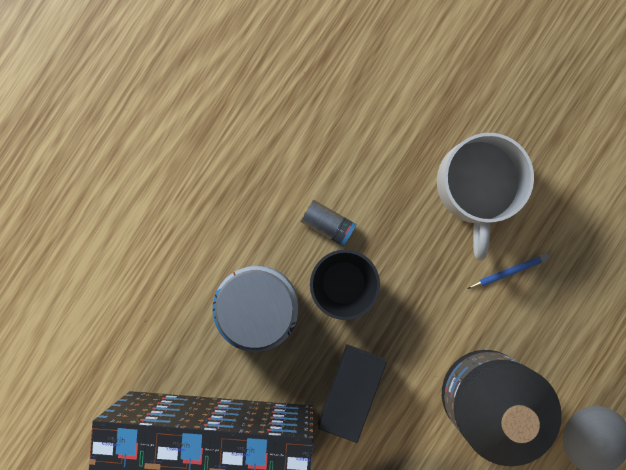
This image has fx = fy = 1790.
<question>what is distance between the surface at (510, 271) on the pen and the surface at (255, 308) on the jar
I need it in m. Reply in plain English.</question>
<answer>Measured in 3D, the distance from the surface at (510, 271) on the pen to the surface at (255, 308) on the jar is 0.3m.</answer>
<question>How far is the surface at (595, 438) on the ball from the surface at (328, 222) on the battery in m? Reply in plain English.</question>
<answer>As the crow flies, the surface at (595, 438) on the ball to the surface at (328, 222) on the battery is 0.3m.</answer>
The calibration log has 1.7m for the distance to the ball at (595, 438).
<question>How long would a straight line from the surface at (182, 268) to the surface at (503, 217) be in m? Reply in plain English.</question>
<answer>From the surface at (182, 268) to the surface at (503, 217) it is 0.3m.</answer>
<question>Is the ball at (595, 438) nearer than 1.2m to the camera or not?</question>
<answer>Nope</answer>
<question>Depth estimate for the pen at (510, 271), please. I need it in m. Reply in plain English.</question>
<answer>The pen at (510, 271) is at a depth of 1.8m.</answer>
